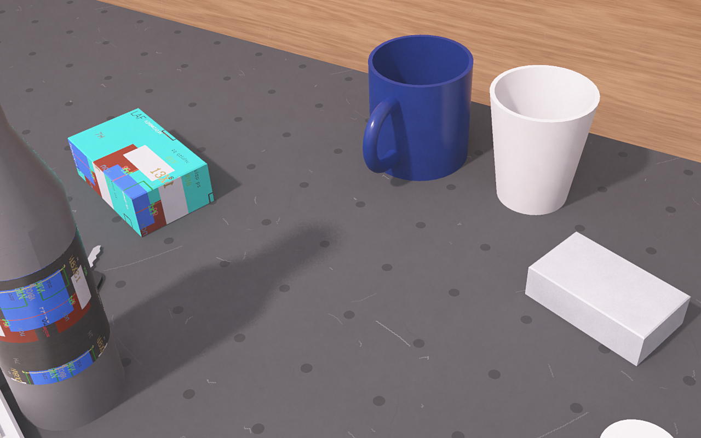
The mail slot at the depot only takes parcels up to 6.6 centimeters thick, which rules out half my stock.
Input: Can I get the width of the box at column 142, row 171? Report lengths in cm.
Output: 6.7
